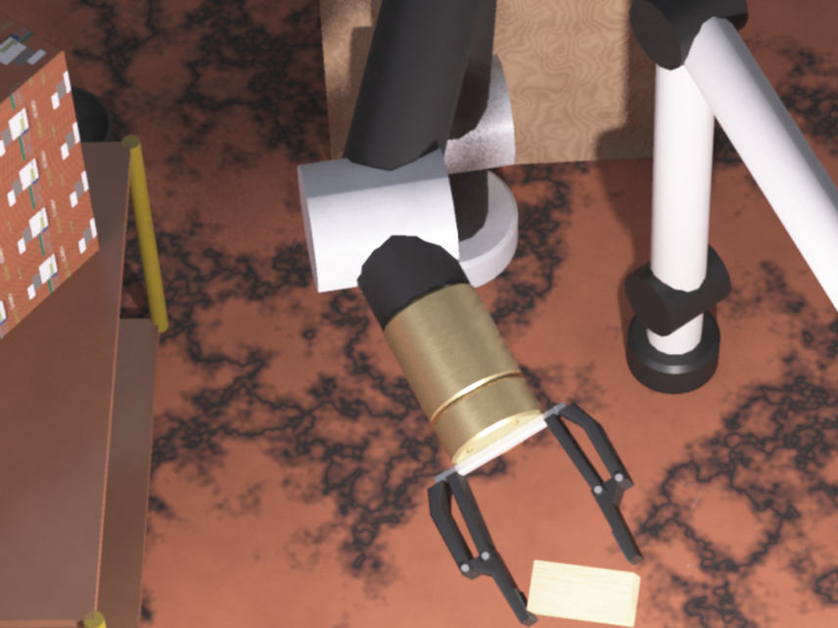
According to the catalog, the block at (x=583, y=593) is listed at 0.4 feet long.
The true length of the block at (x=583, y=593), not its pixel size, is 0.4 feet.
